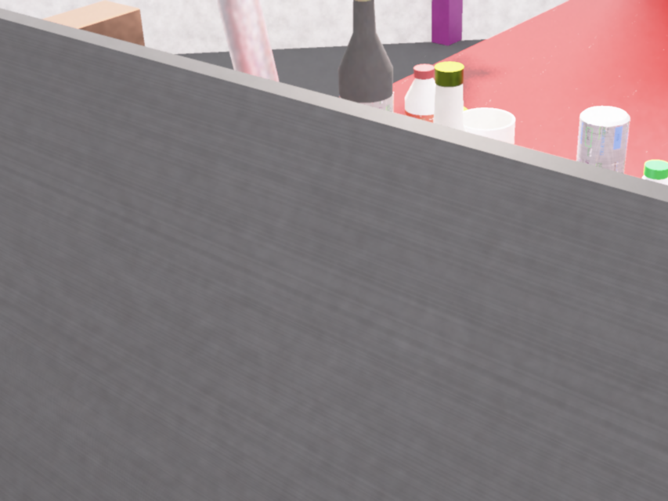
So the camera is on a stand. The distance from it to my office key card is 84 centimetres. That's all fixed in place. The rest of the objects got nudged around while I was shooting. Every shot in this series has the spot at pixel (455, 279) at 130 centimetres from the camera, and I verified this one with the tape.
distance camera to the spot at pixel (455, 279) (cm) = 130
